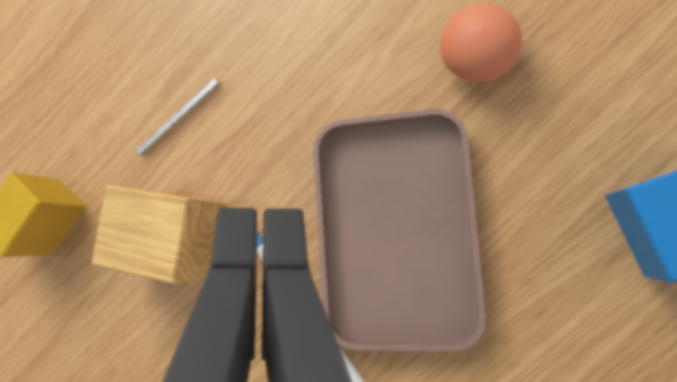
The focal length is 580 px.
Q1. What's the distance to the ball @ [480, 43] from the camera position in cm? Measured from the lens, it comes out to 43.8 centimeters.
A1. 43.8 centimeters

